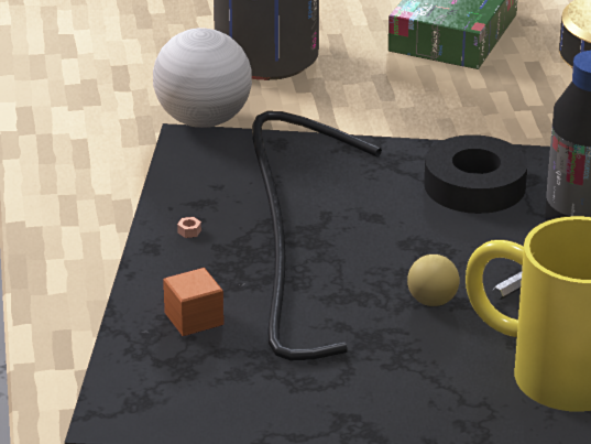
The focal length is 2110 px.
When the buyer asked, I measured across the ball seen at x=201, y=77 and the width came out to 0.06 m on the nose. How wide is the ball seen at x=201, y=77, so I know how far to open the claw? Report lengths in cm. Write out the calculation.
True span = 6.0 cm (given)
Answer: 6.0 cm
